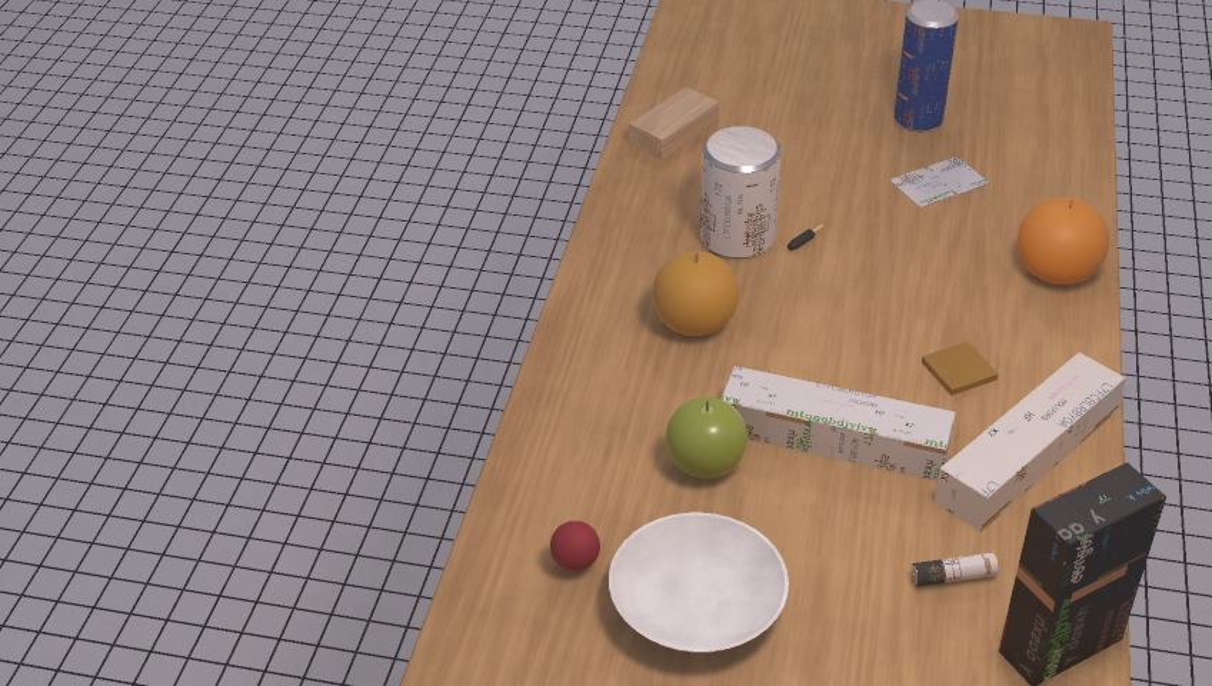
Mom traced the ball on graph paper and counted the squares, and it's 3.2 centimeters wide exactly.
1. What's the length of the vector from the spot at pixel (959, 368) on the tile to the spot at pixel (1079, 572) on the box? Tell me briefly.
29.7 centimeters
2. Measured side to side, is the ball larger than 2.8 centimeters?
Yes
